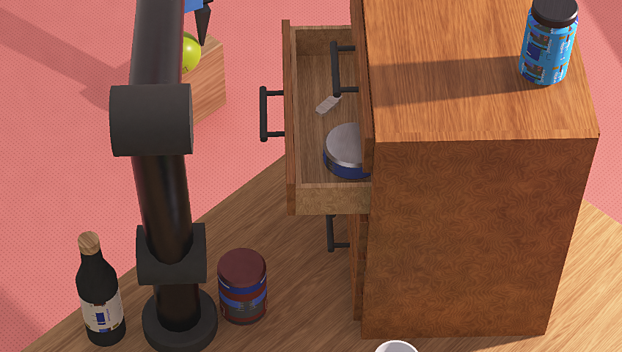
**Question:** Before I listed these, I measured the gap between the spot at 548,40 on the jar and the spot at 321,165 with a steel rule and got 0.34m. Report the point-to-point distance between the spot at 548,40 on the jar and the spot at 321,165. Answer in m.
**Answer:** 0.34 m

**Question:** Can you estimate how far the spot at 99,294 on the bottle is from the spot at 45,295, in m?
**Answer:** approximately 1.21 m

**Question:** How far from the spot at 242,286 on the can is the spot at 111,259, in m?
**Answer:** approximately 1.24 m

